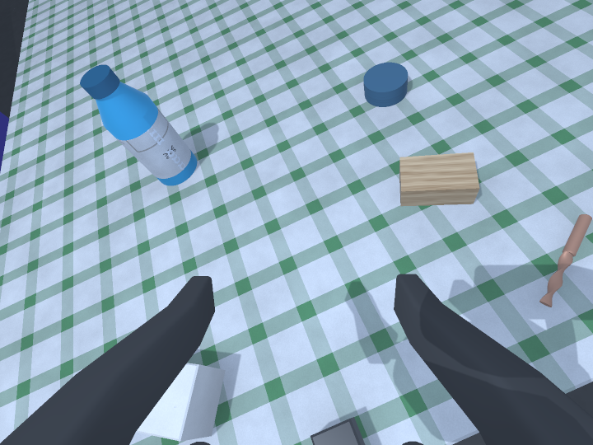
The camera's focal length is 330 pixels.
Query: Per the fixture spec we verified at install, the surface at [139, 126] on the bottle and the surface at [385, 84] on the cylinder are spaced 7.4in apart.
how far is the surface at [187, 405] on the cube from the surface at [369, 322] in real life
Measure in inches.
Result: about 4.2in
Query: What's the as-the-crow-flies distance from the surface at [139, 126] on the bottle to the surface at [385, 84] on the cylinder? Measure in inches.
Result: 7.4in
